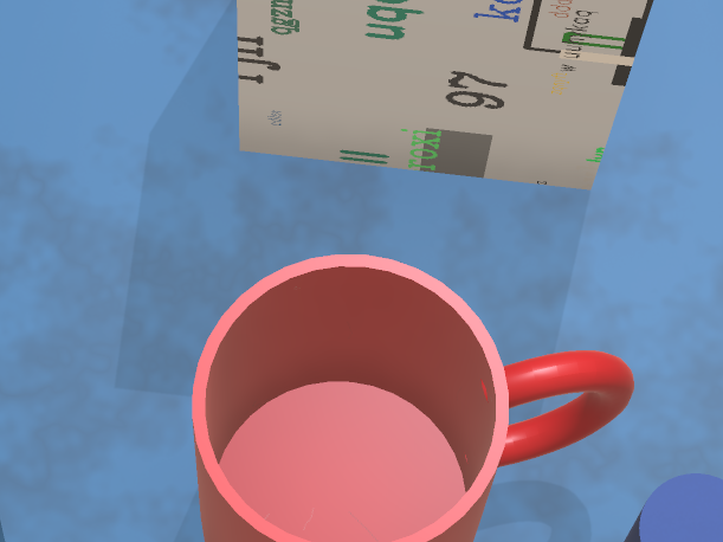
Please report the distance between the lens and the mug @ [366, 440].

75.4 cm

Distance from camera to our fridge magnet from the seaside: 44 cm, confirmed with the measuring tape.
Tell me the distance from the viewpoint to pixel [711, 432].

76.2 cm

